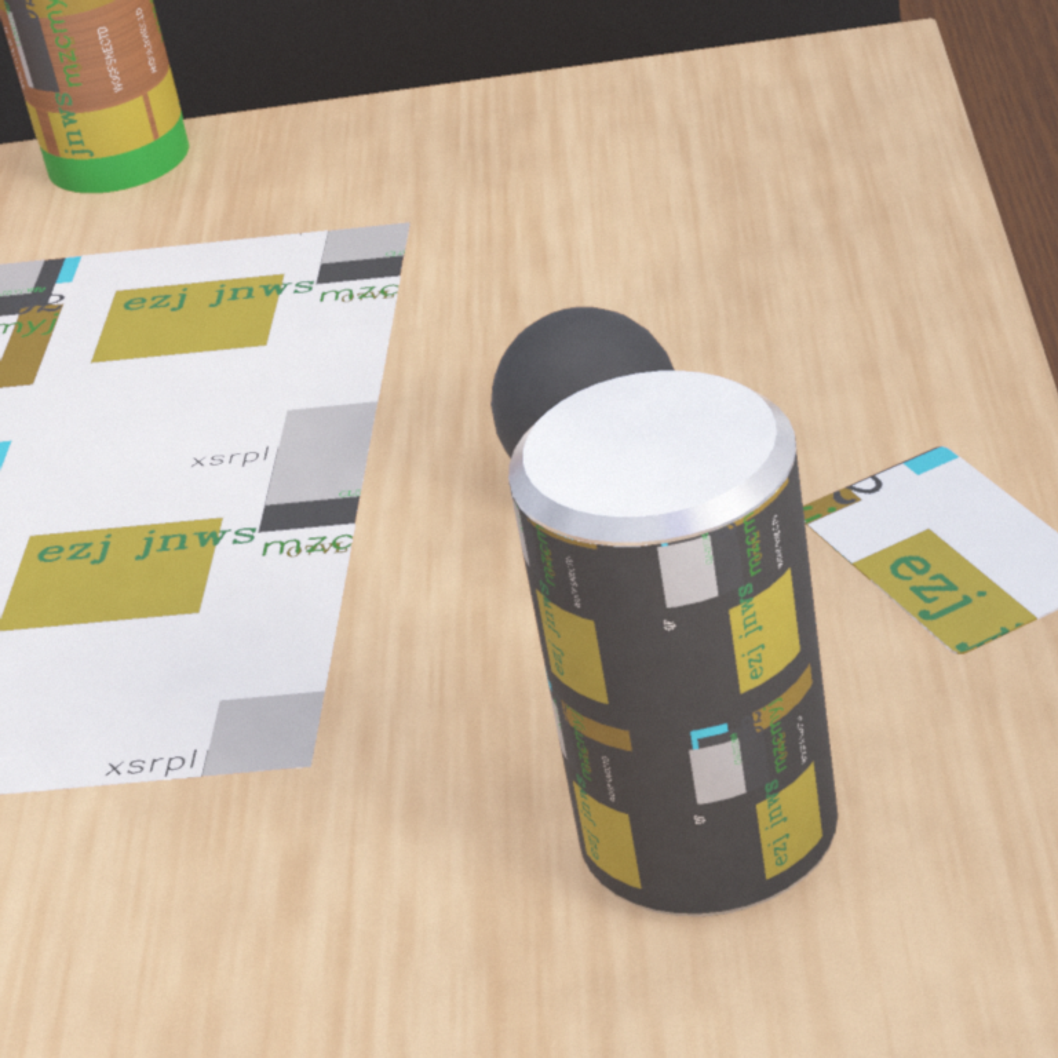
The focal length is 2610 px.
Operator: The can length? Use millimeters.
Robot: 133
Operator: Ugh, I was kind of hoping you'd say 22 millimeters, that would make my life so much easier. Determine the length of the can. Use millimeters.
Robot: 133
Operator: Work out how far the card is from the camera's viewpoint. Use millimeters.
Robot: 749
